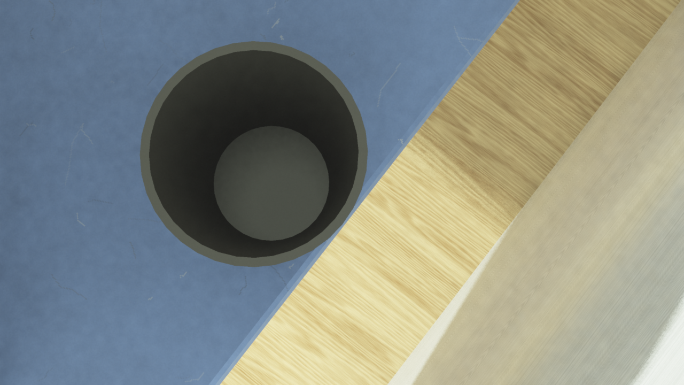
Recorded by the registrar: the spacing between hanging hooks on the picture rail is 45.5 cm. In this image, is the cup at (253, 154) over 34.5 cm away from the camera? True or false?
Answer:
True
